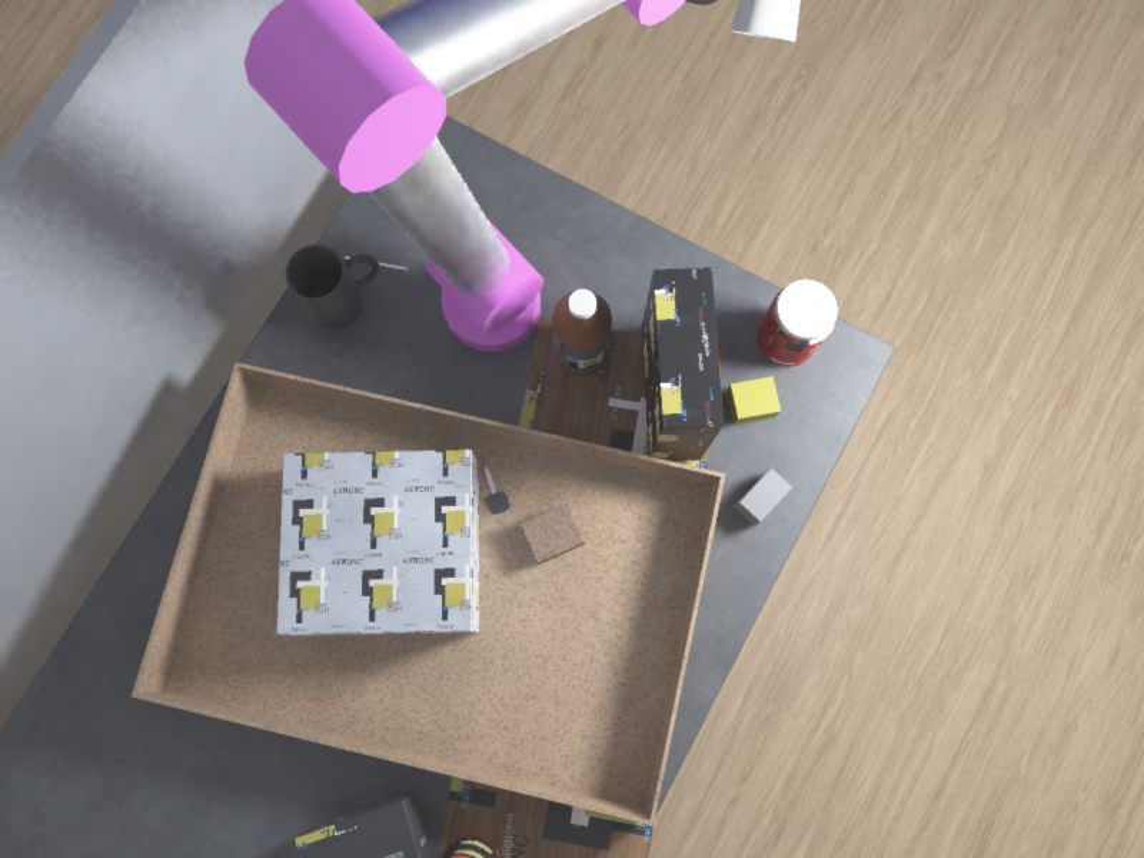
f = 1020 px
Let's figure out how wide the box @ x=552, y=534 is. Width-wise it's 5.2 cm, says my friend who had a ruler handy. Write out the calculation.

Actual size = 5.2 cm (given)
There's nothing to calculate: the width is 5.2 cm.
